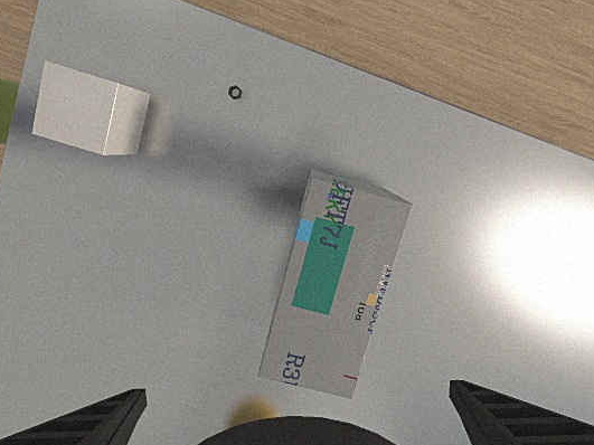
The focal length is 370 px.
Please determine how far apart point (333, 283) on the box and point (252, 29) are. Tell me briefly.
Close to 208 millimetres.
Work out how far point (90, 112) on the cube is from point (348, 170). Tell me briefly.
~195 millimetres
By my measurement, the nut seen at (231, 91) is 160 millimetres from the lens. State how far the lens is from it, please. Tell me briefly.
It's 160 millimetres away.
